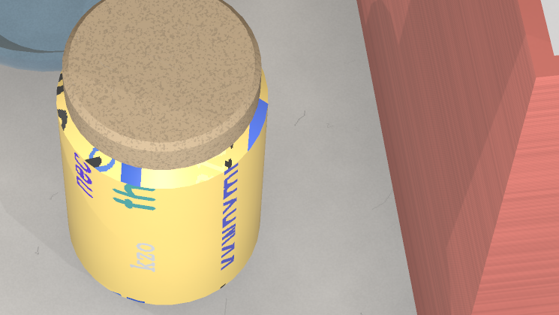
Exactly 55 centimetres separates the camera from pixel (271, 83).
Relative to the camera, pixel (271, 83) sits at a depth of 55 centimetres.
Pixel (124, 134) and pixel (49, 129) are 9 centimetres apart.
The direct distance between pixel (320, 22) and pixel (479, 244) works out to 14 centimetres.
